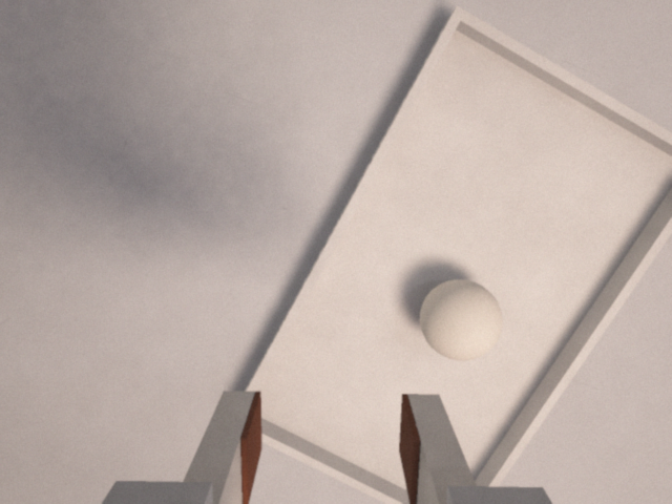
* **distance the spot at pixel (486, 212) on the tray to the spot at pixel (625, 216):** 7.7 centimetres.
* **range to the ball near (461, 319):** 23.8 centimetres.
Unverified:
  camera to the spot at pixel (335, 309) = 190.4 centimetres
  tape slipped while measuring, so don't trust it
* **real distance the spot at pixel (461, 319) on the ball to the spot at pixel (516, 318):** 6 centimetres.
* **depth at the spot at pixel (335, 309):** 28.1 centimetres.
